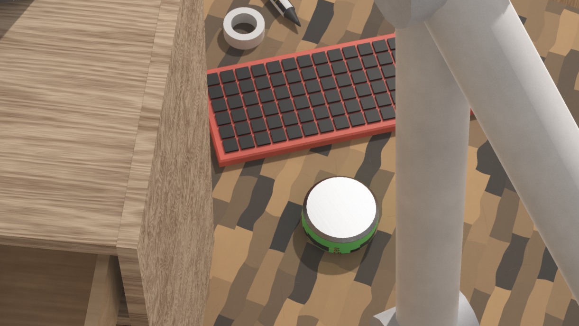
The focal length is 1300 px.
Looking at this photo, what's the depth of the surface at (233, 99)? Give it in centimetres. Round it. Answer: 153 cm.
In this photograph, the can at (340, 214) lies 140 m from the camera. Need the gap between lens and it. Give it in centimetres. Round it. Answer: About 143 cm, going by the photo. Is 140 m a typo?
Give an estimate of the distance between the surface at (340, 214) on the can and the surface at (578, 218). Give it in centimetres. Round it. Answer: 57 cm.
